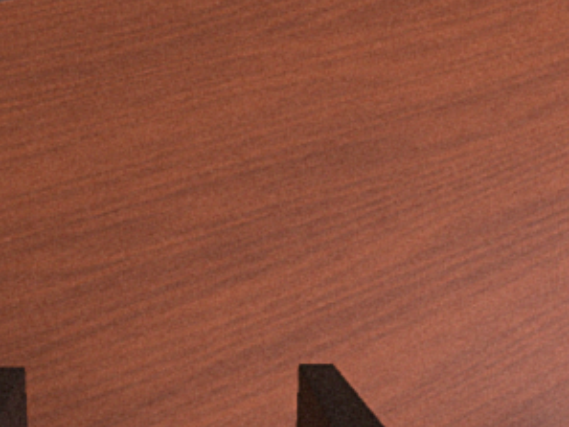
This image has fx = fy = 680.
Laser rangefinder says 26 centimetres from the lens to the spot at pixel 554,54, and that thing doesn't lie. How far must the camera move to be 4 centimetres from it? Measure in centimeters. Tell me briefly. That would be 22 centimetres.
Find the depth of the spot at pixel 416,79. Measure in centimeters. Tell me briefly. Along the camera's viewing axis, the spot at pixel 416,79 is 23.4 centimetres out.
